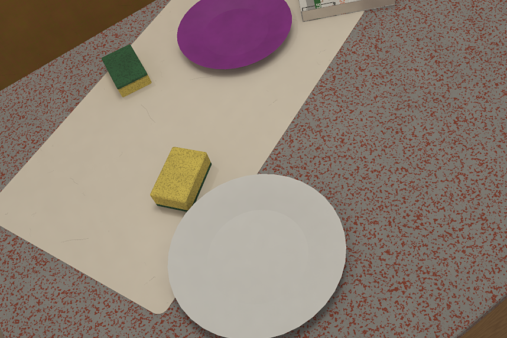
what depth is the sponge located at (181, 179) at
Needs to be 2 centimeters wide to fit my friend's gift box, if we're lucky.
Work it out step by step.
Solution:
Physical span ≈ 7.0 cm
Opposite edges: (162, 169), (201, 188)
Apparent span = √((201 - 162)² + (188 - 169)²) = 43 px
Focal length ≈ 540 px
Distance = focal length · physical span / apparent span = 540 · 7.0 / 43 = 87.9 cm
